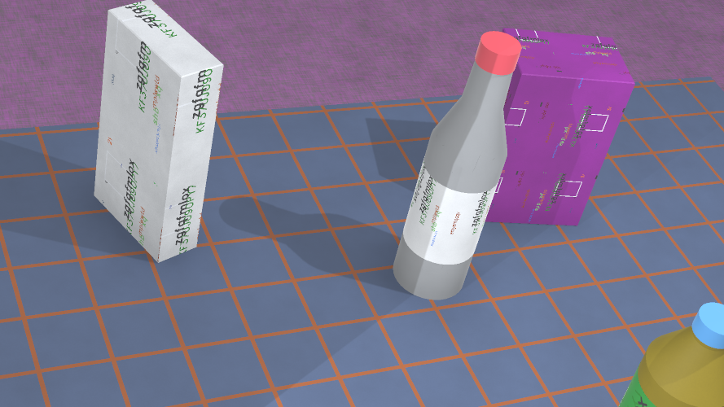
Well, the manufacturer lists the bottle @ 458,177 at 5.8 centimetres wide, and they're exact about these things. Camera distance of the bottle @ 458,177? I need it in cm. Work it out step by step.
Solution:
Real size = 5.8 cm (given)
Edges: (426, 153), (499, 177)
Apparent size = sqrt((499 - 426)^2 + (177 - 153)^2) = 77 px
Focal length: about 1290 px
Depth = focal length * real size / apparent size = 1290 * 5.8 / 77 = 97.2 cm
